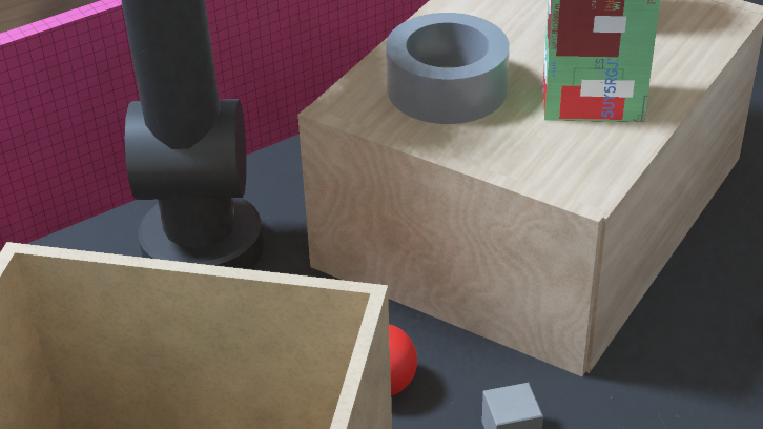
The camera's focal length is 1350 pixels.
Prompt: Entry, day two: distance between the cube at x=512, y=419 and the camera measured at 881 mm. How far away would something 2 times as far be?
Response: That would be 1762 mm.

